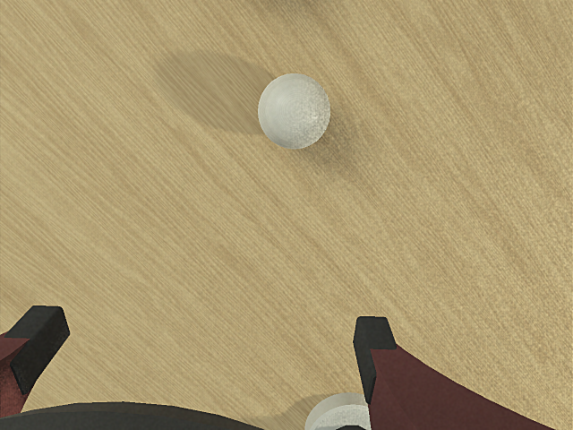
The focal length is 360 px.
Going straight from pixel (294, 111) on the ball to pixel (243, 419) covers 32.2 cm.
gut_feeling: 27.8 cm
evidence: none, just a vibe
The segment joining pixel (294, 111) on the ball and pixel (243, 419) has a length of 32.2 cm.
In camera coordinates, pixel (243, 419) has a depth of 38 cm.
